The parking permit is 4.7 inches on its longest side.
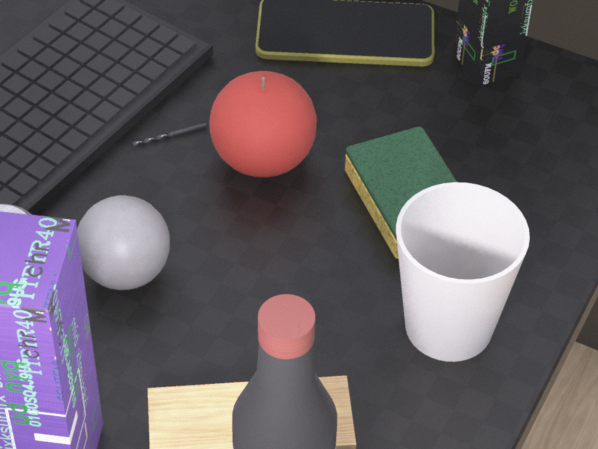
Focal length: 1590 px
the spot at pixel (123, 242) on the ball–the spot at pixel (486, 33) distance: 14 inches
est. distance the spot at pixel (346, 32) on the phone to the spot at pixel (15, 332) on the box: 20 inches
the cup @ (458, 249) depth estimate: 44 inches
